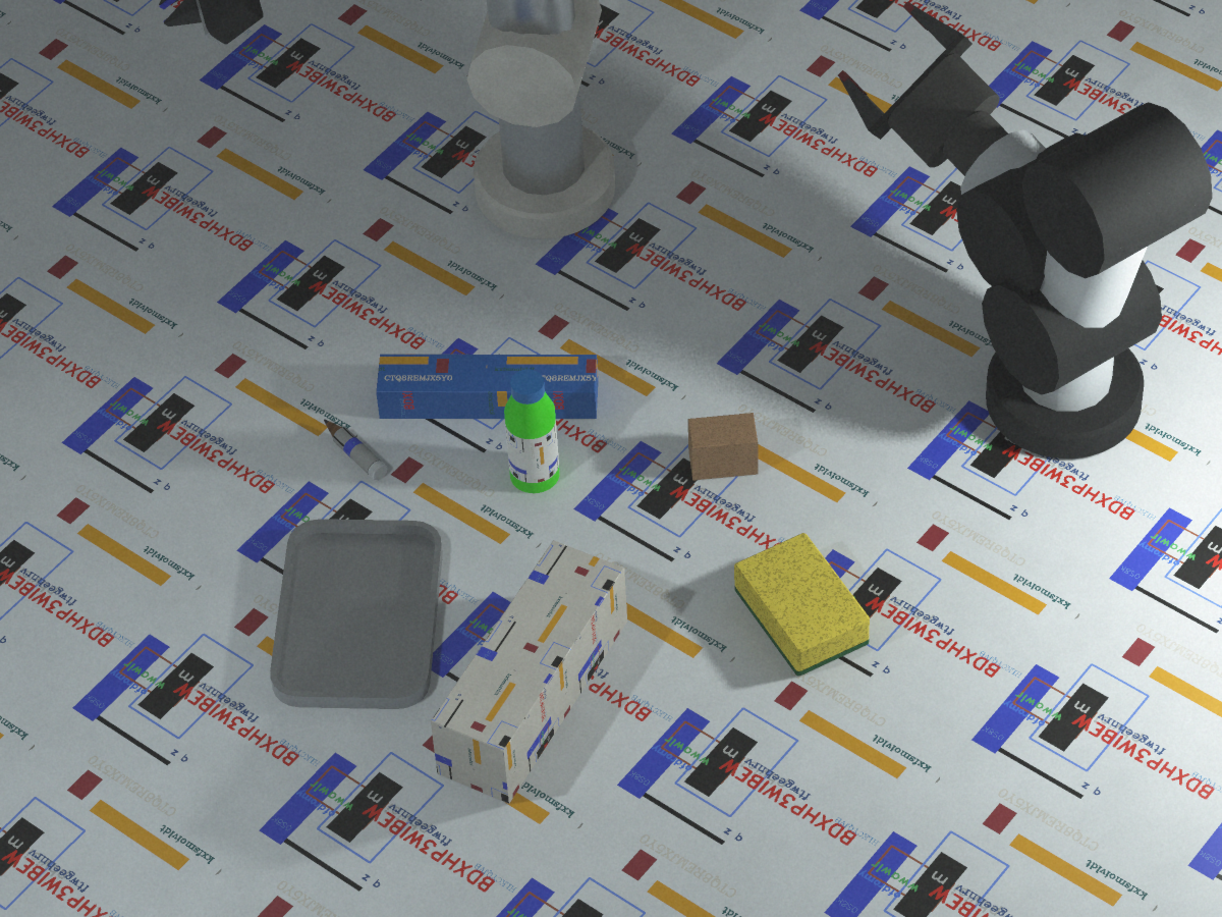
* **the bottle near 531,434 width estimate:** 0.04 metres.
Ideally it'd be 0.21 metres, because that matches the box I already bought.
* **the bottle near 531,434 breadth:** 0.04 metres.
